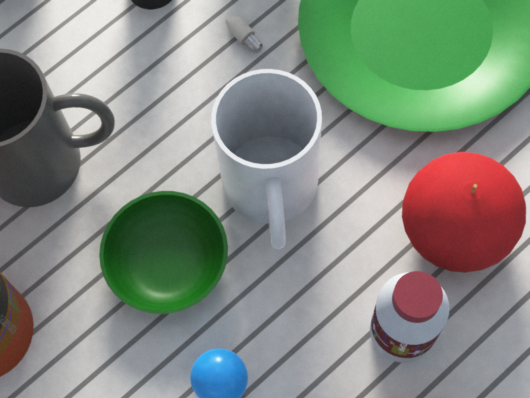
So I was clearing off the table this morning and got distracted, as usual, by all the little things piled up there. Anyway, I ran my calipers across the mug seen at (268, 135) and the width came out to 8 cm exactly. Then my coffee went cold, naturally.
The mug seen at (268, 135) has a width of 8 cm.
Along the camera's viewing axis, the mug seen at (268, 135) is 83 cm out.
